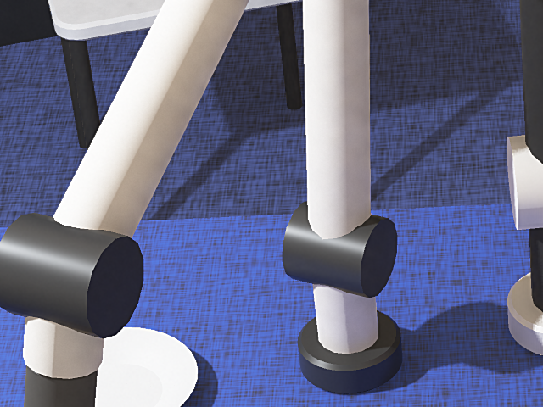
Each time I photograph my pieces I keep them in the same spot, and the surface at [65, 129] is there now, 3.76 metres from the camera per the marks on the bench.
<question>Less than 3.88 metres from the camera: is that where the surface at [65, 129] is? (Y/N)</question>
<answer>Y</answer>
